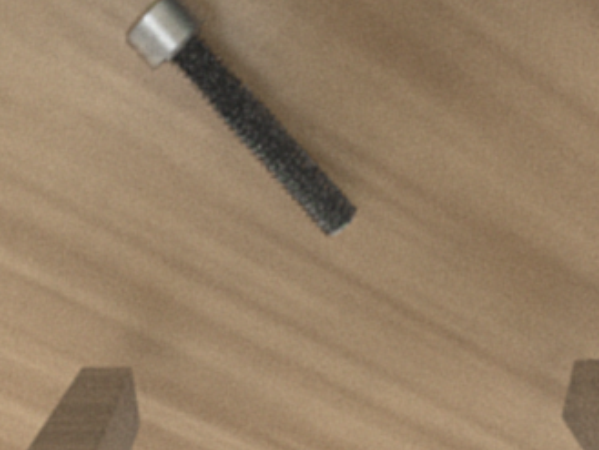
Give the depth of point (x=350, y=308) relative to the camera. ~9 cm
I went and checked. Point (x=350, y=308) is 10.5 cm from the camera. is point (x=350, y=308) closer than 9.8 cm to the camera no
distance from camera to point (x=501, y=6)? ~8.4 cm
